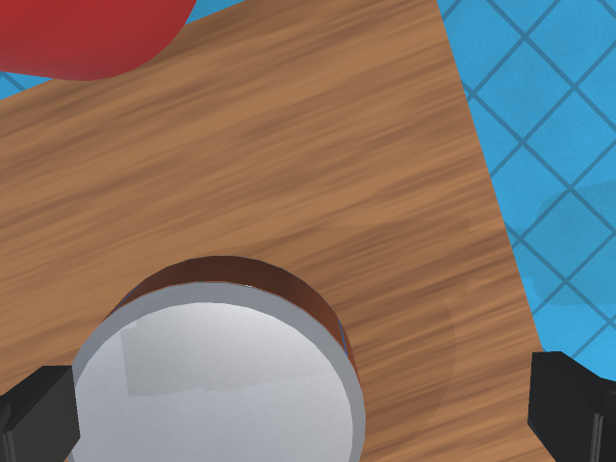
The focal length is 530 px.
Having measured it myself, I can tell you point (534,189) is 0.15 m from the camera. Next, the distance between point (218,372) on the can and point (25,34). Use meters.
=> 0.081 m.
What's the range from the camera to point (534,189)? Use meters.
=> 0.15 m.
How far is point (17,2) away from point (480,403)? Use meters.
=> 0.156 m.
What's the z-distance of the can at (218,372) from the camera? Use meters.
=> 0.126 m.
